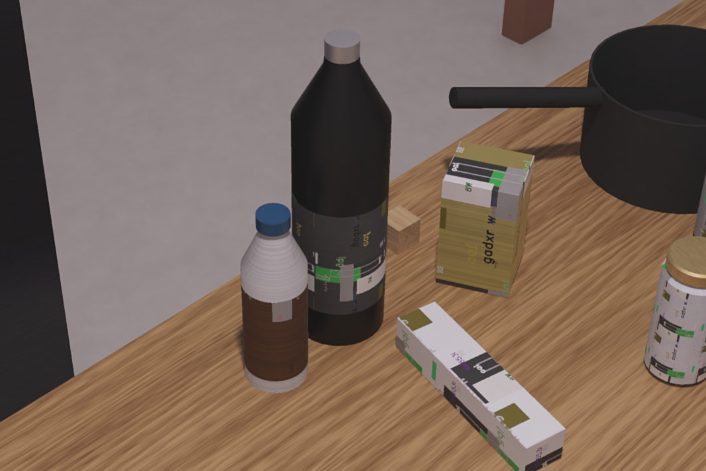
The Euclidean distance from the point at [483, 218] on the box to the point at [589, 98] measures 0.22 m.
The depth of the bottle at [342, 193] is 1.25 m.
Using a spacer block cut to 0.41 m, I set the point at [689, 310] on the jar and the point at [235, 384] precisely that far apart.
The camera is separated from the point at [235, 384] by 1.31 m.
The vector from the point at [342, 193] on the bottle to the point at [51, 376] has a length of 1.14 m.
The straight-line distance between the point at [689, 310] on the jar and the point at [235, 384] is 0.41 m.
